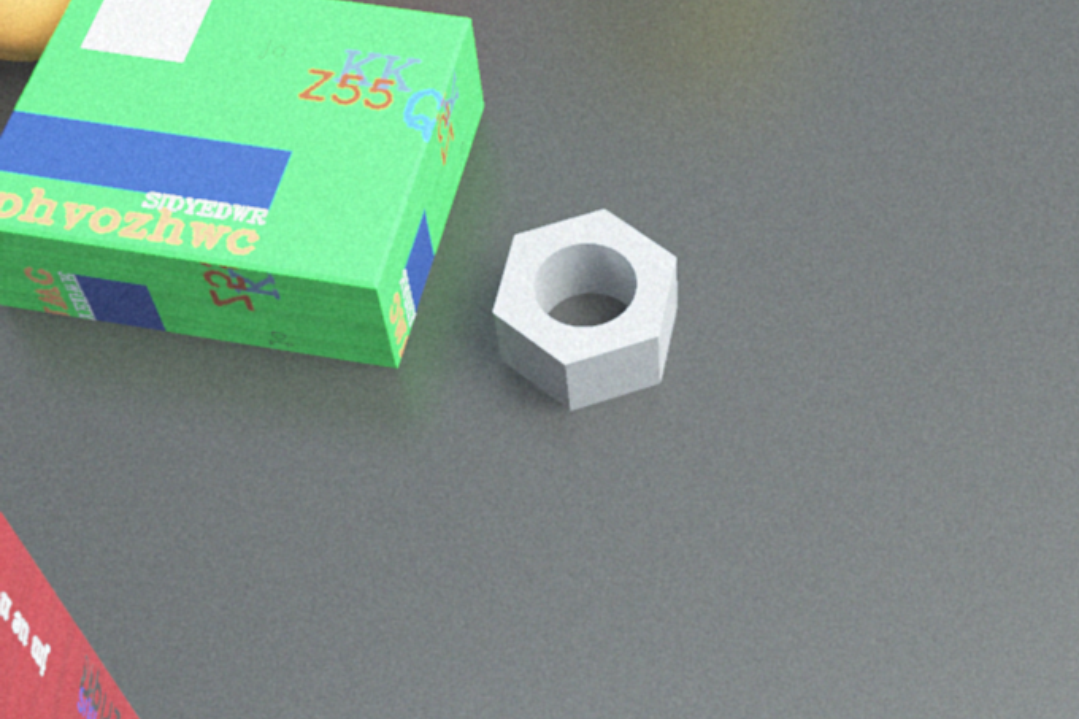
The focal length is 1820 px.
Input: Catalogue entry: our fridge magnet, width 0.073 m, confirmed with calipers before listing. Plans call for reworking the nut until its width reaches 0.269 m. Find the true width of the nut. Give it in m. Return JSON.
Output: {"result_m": 0.035}
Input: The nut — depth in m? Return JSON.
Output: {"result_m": 0.364}
